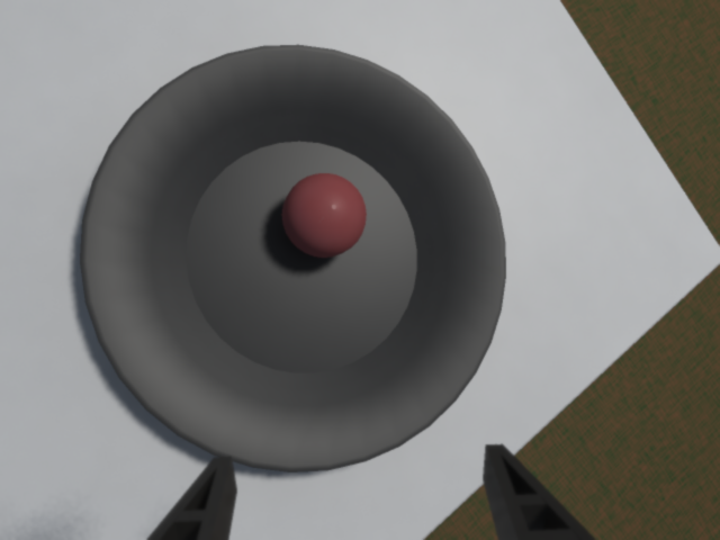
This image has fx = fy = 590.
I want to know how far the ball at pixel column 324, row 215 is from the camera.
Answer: Roughly 28.1 centimetres from the viewpoint.
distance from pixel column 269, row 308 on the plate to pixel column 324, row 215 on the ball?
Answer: Just about 6.3 centimetres.
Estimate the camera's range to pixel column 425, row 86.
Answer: Roughly 35.4 centimetres.
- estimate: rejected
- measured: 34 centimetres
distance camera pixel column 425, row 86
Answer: According to the information above, 34 centimetres.
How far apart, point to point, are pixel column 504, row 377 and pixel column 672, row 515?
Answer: I get 91.6 centimetres.
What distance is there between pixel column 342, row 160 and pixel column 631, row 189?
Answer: It comes to 18.6 centimetres.
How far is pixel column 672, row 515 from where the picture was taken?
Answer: 103.5 centimetres from the camera.
